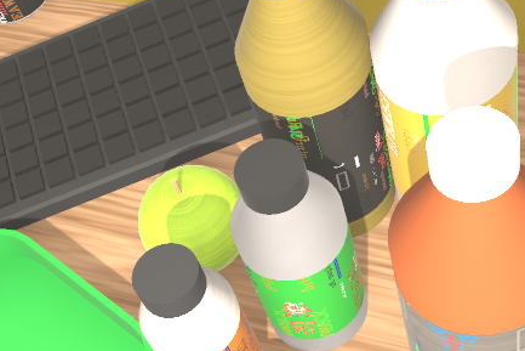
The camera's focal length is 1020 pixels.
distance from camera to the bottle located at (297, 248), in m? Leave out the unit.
0.441
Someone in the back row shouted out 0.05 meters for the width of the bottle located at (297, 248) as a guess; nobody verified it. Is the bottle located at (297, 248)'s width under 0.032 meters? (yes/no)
No
